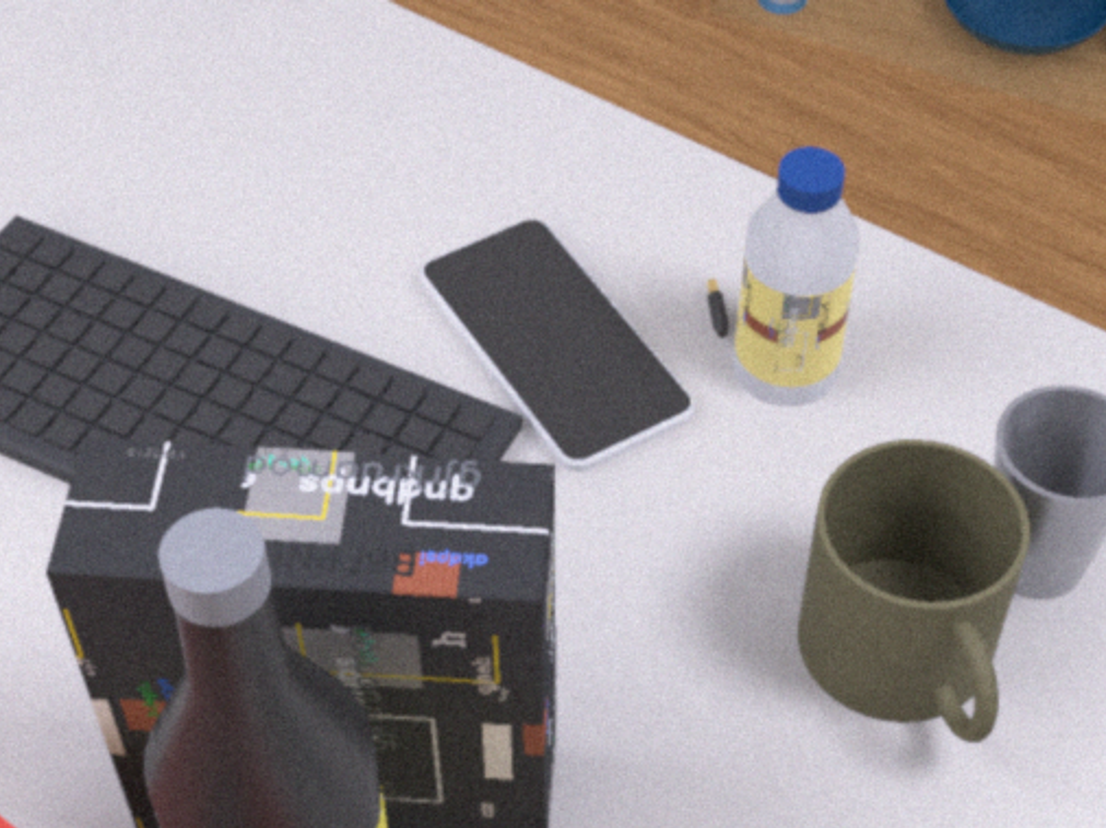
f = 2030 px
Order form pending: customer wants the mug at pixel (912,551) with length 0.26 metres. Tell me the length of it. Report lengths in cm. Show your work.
Depth ≈ 88.6 cm
Endpoints: (887, 720), (938, 443)
Size in the image = √((938 - 887)² + (720 - 443)²) = 282 px
Real size = depth × size in the image / focal length = 88.6 × 282 / 2030 = 12.3 cm
